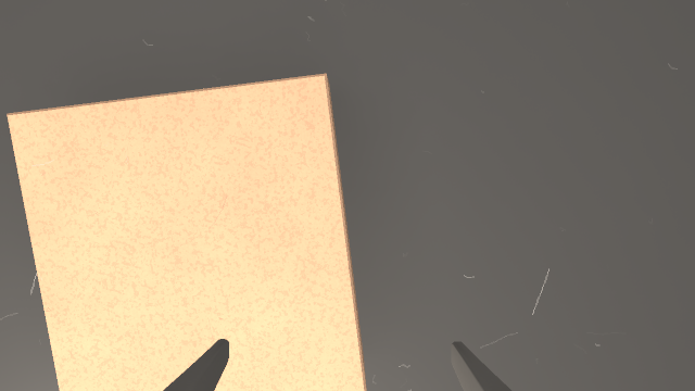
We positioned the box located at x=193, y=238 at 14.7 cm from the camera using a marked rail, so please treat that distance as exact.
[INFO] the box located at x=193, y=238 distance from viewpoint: 14.7 cm
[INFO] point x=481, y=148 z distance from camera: 17.6 cm
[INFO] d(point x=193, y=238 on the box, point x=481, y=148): 9.8 cm
